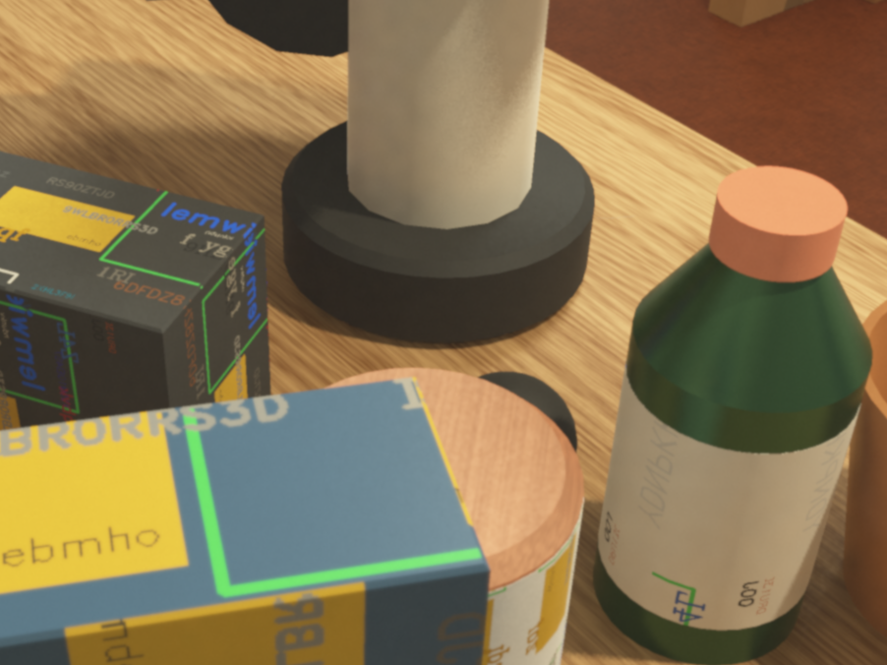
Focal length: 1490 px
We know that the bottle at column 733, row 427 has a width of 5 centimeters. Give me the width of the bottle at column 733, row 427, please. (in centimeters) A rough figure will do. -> 5
